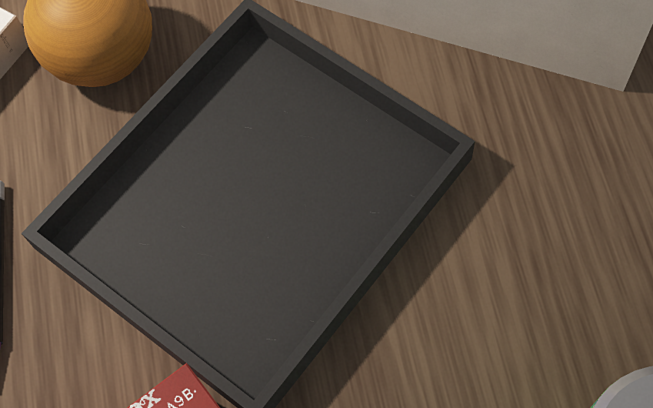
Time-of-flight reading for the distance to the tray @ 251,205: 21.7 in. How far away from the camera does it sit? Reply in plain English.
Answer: Depth: 21.7 in.
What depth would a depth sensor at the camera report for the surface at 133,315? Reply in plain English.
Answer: 20 in.
